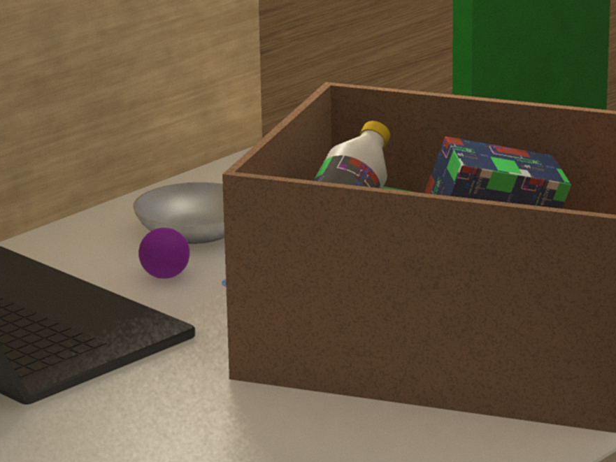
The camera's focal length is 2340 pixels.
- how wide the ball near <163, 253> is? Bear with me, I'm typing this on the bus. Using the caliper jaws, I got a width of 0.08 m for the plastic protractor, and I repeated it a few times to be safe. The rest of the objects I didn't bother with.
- approx. 0.05 m
